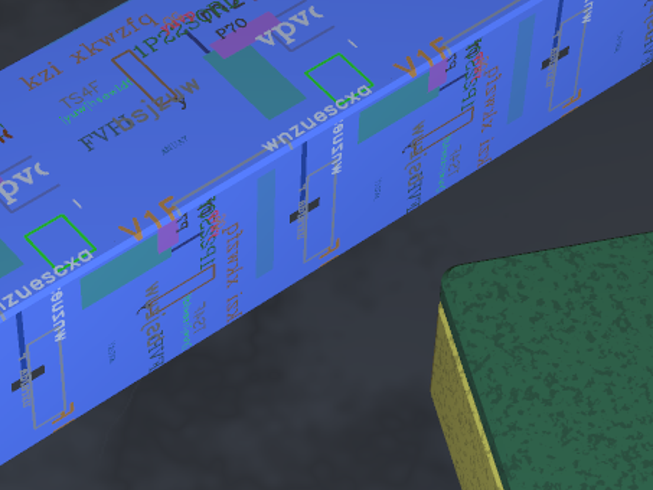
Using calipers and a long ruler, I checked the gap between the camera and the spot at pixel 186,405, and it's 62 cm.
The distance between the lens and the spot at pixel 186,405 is 62 cm.
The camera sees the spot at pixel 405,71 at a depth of 61.7 cm.
